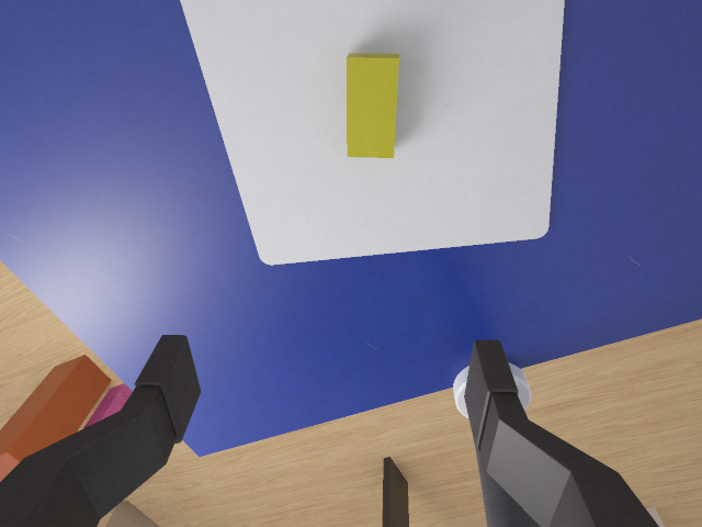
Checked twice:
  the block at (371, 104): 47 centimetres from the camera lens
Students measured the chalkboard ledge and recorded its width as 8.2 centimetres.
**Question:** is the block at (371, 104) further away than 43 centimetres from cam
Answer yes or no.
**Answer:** Yes

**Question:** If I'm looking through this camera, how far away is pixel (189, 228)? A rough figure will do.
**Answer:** 60 centimetres

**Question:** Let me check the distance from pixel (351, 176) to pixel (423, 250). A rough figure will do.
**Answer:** 14 centimetres

